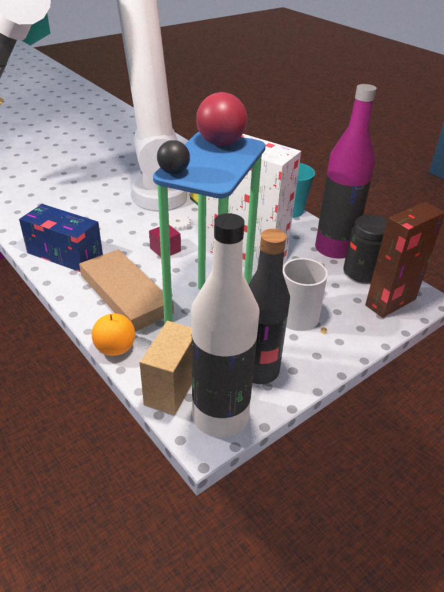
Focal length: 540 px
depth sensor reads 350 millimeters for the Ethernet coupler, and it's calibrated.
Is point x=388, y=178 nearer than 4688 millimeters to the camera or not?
yes
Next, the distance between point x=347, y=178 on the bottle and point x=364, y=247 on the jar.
roughly 118 millimeters
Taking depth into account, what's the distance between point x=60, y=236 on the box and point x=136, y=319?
My estimate is 217 millimeters.
